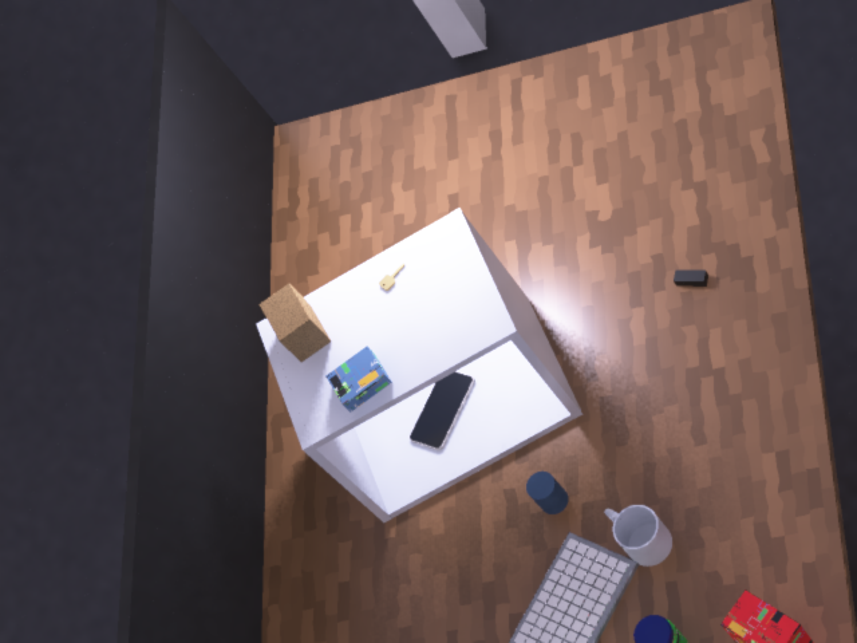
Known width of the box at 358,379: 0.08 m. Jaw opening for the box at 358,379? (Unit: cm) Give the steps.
Actual size = 8.0 cm (given)
No estimate is needed, so the answer is 8.0 cm.
